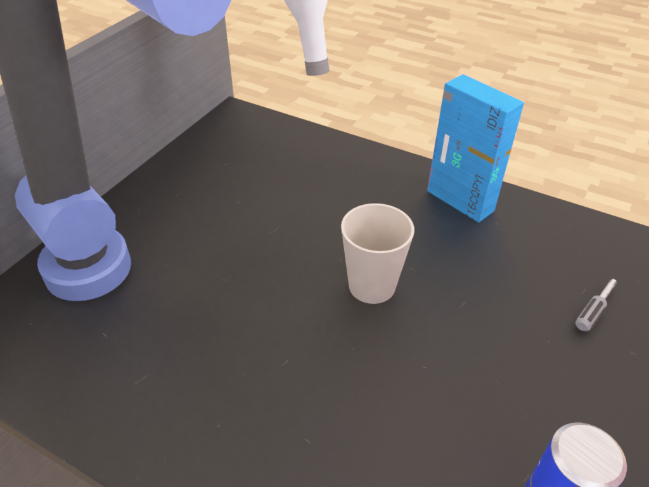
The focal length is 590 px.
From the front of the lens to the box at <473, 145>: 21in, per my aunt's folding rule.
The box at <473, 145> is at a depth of 21in.
